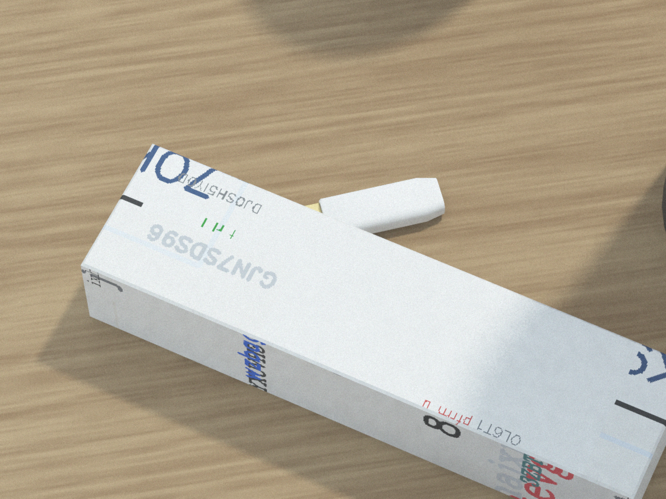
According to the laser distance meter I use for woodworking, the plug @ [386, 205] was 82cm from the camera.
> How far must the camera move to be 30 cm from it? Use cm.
Going by the figure you gave, it's 52 cm.
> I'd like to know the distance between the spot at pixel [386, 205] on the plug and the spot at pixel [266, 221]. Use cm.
It comes to 5.1 cm.
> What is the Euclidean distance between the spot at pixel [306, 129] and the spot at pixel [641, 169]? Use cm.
11.1 cm
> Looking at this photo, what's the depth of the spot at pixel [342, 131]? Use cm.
It's 84.4 cm away.
